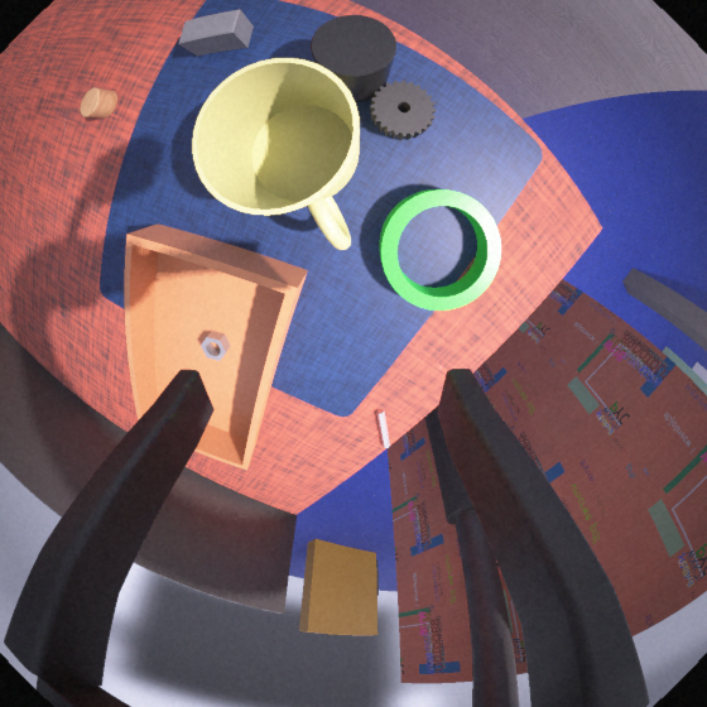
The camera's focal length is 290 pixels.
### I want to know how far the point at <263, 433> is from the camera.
359 mm.

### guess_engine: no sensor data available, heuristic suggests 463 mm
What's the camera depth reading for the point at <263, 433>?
359 mm.

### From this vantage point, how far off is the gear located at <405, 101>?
148 mm.

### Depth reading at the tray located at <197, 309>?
260 mm.

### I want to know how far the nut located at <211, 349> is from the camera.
278 mm.

